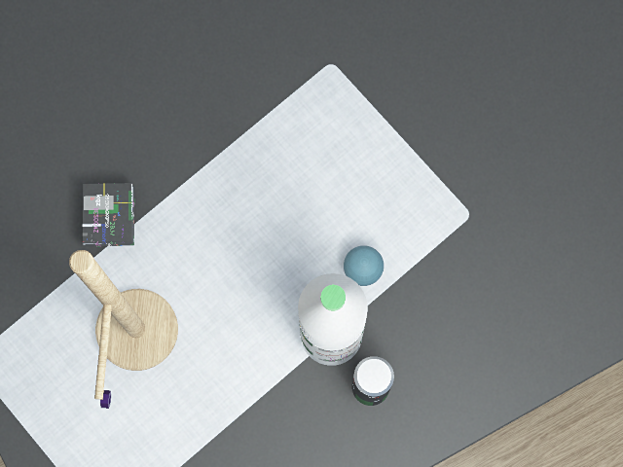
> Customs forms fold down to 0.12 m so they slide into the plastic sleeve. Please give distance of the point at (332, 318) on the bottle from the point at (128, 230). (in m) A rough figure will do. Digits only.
0.4
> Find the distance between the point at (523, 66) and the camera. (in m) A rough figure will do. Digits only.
2.1
